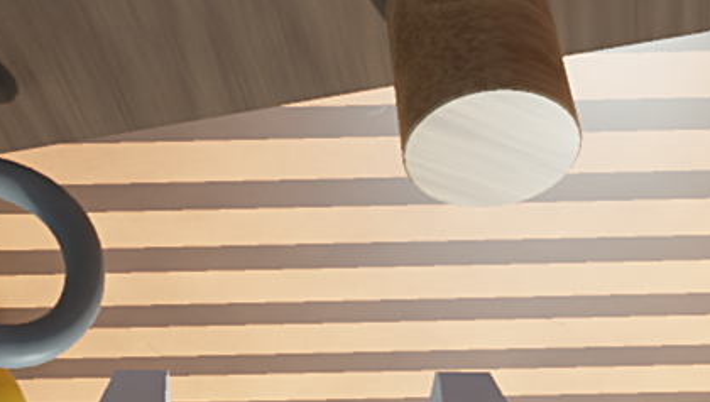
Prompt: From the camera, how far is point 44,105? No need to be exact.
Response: approximately 32 cm

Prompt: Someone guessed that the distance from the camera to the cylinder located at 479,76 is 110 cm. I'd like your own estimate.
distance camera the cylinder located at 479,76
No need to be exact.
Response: approximately 26 cm

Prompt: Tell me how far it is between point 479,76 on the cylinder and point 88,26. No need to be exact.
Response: approximately 10 cm

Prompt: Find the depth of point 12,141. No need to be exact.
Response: approximately 33 cm

